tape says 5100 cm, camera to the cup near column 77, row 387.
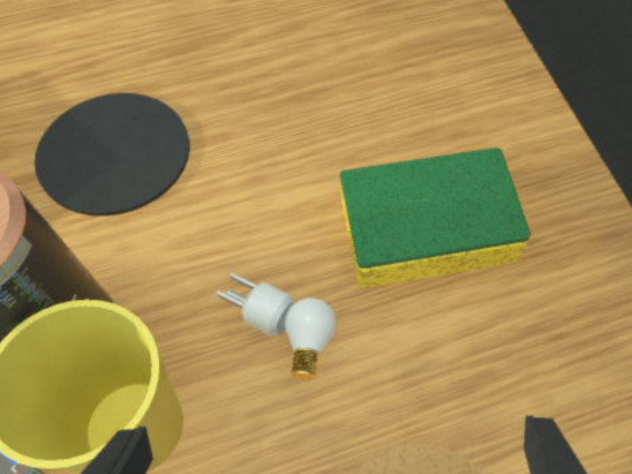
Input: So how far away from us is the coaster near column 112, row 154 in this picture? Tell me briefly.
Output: Roughly 44.8 cm.
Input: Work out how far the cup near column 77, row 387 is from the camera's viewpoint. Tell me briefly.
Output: About 34.5 cm, going by the photo. Is 5100 cm a typo?
